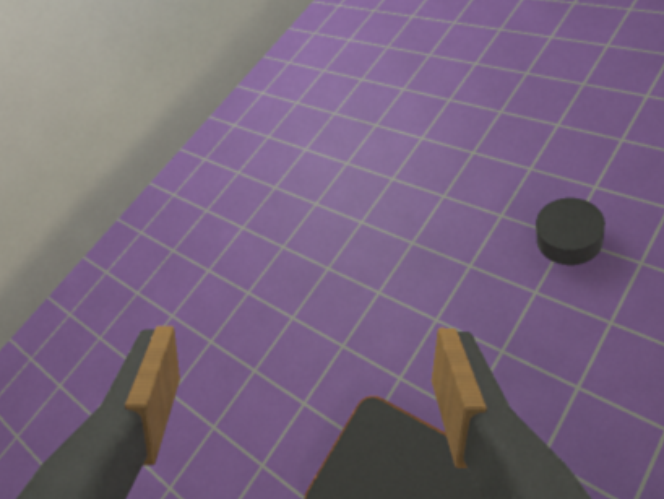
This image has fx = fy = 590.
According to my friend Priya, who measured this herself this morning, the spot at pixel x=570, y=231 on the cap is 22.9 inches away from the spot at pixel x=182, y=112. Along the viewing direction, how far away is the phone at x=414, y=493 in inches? 14.6 inches
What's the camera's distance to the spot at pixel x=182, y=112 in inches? 32.5 inches
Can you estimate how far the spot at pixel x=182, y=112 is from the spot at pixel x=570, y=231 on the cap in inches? 22.9 inches
